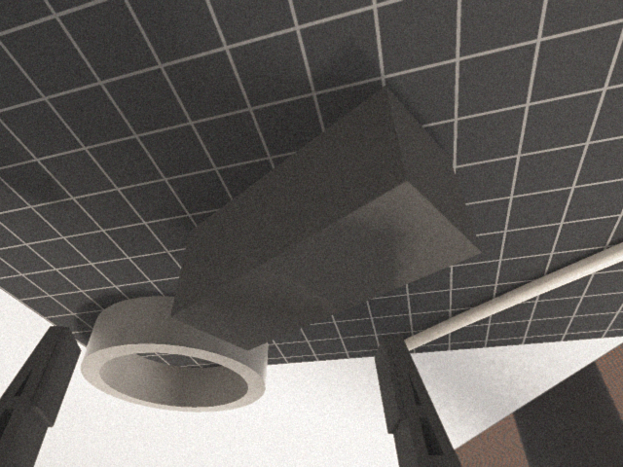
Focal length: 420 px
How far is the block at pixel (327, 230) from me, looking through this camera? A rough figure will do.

Roughly 10 centimeters.

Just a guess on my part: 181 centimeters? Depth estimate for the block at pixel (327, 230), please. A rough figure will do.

Roughly 10 centimeters.

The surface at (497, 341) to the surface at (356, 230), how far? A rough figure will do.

Roughly 16 centimeters.

